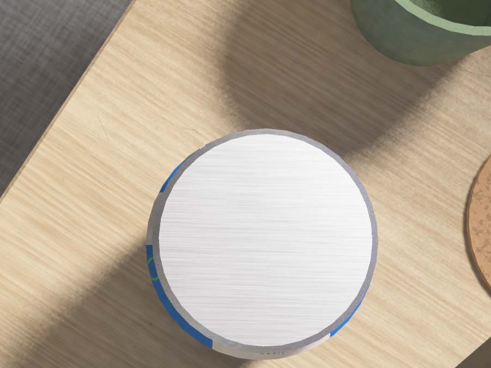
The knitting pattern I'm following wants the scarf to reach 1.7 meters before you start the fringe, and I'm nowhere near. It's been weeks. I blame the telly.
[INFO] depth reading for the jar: 0.272 meters
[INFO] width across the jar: 0.064 meters
